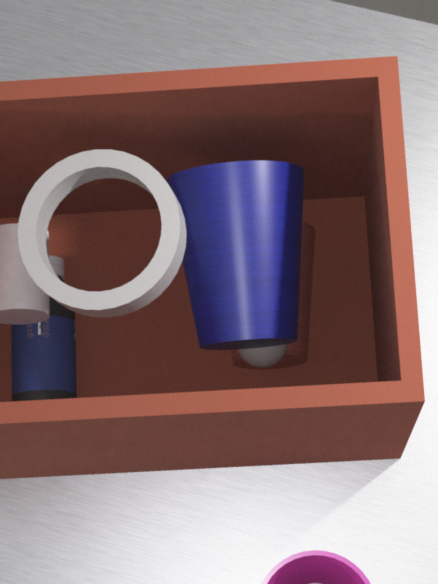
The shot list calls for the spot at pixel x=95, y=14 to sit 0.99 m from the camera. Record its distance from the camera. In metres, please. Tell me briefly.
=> About 1.09 m.
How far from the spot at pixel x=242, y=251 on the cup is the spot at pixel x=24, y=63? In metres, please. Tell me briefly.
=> They're about 0.31 m apart.
